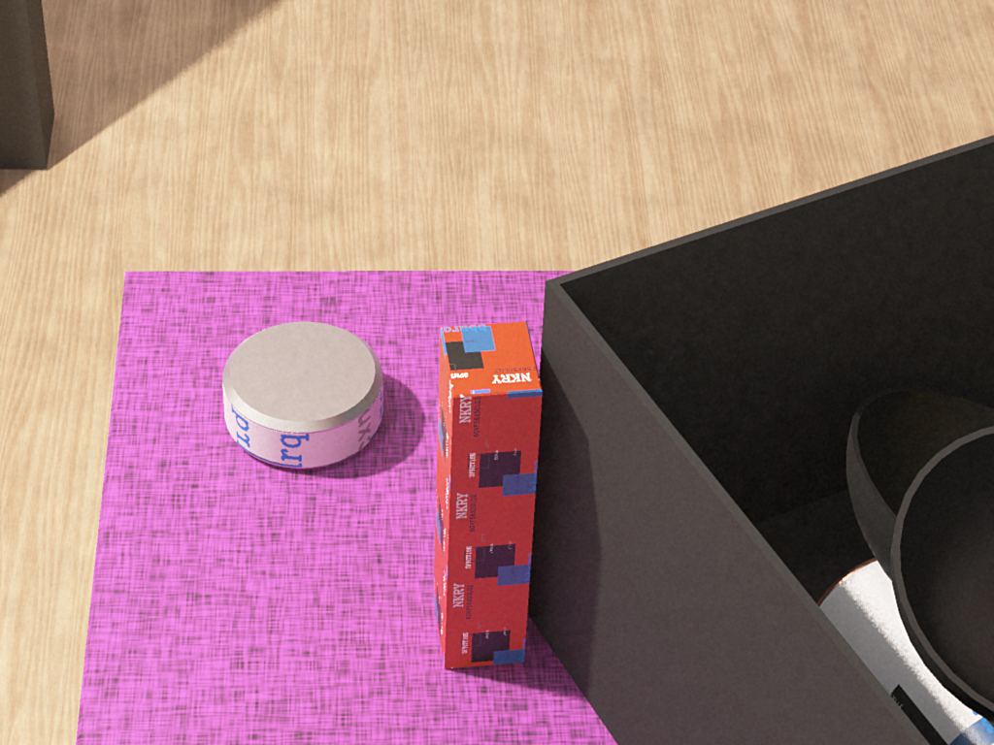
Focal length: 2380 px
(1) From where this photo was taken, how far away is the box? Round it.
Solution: Around 1.08m.
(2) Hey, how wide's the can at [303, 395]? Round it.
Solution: 0.08m, roughly.
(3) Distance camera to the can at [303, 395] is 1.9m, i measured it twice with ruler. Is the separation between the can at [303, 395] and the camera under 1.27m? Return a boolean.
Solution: False
